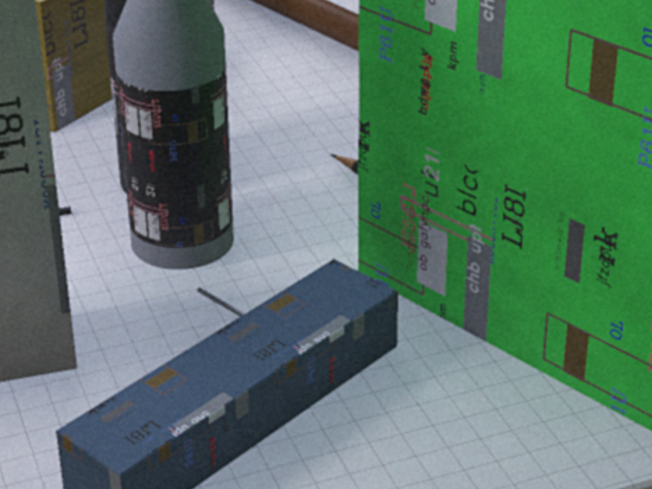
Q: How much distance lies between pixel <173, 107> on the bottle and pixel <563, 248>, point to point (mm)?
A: Measured in 3D, the distance from pixel <173, 107> on the bottle to pixel <563, 248> is 222 mm.
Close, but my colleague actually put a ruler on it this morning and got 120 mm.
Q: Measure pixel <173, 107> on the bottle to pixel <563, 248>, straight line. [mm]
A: The segment joining pixel <173, 107> on the bottle and pixel <563, 248> has a length of 120 mm.
